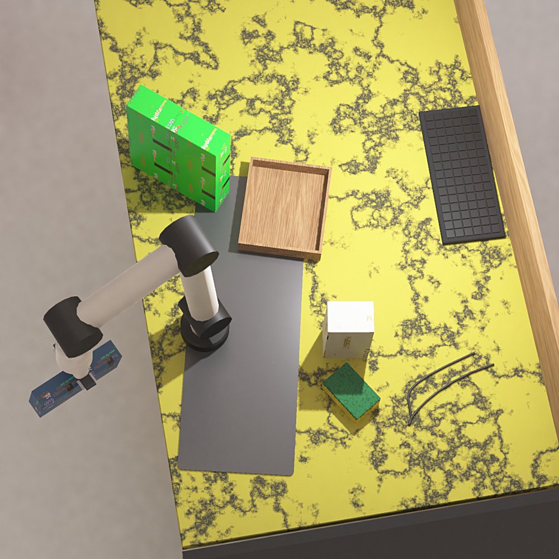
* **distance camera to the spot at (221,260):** 3.8 metres
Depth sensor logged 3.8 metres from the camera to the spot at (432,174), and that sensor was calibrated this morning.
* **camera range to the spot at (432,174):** 3.8 metres
